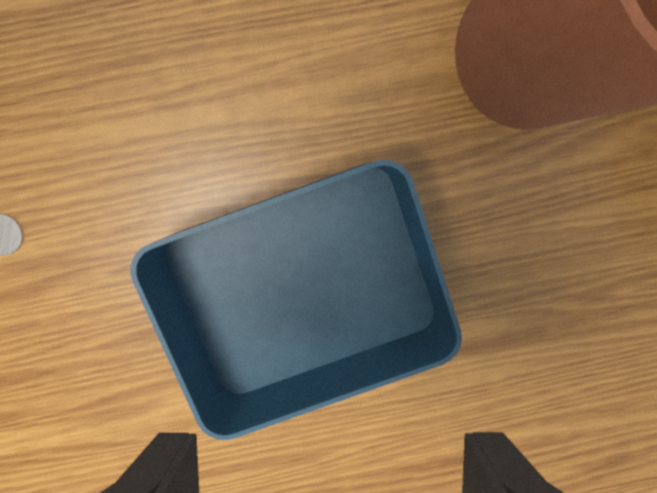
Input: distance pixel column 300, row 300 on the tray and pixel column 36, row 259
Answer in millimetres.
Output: 127 mm
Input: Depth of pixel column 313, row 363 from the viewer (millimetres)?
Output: 212 mm
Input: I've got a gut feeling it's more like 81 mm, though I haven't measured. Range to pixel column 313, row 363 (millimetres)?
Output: 212 mm
